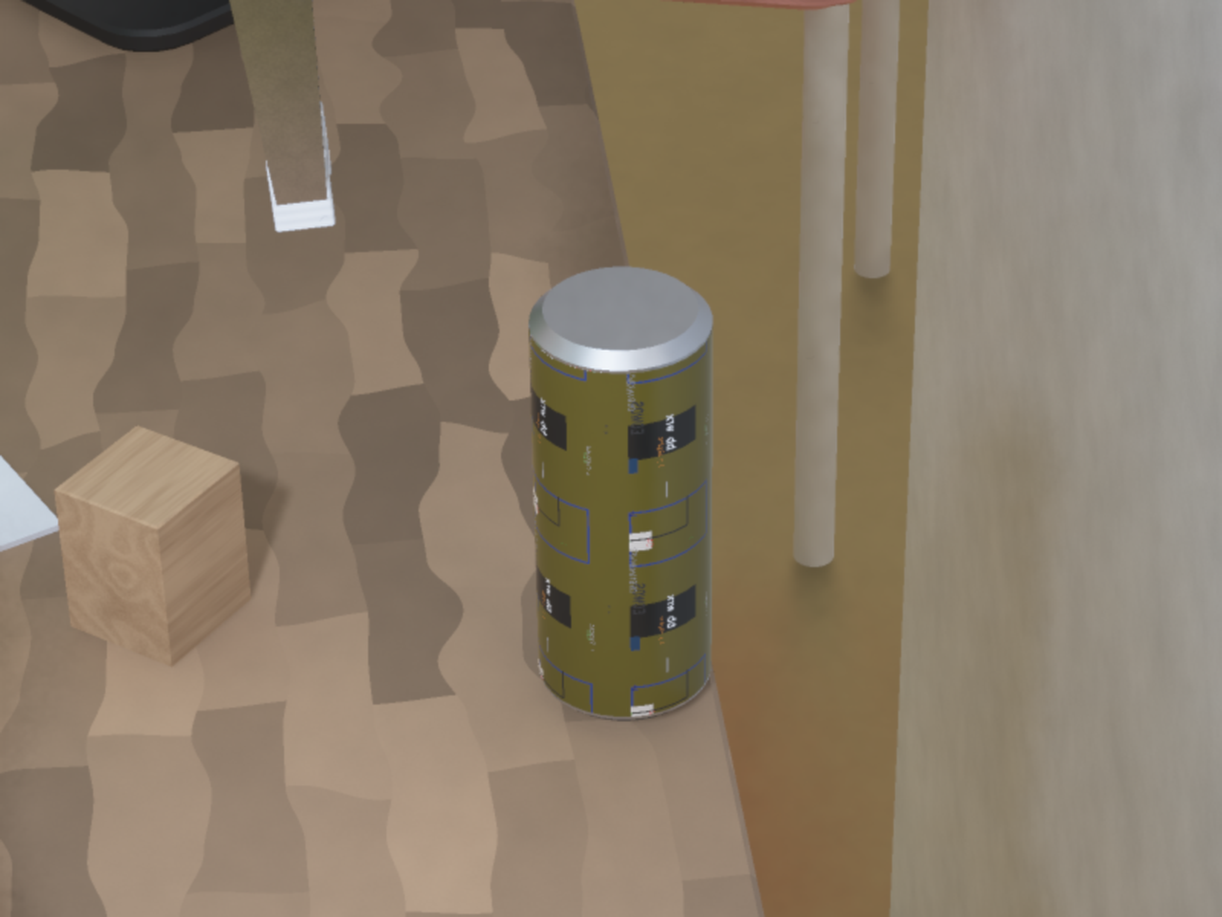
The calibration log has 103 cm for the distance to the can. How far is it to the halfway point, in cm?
That comes to 51.5 cm.
